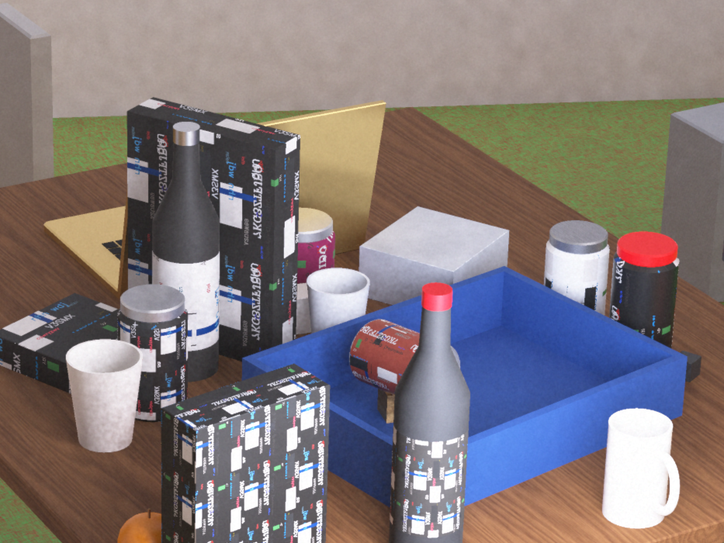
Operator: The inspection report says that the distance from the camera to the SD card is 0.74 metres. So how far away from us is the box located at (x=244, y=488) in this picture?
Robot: Around 2.72 metres.
